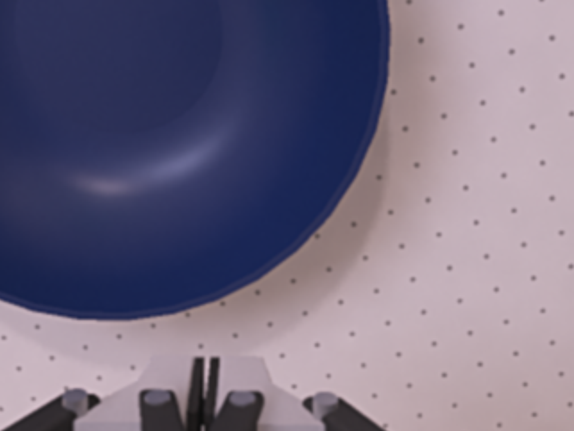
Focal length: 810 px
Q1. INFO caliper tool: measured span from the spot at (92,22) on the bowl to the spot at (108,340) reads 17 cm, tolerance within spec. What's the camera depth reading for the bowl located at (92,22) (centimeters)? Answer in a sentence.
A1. The camera is 37.1 cm from the bowl located at (92,22).

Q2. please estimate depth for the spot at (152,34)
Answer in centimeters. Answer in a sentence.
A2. It's 37.4 cm away.

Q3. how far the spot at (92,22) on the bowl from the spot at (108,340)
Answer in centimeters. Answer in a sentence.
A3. I get 17 cm.

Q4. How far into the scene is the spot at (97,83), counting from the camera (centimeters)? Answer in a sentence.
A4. The depth is 38.2 cm.

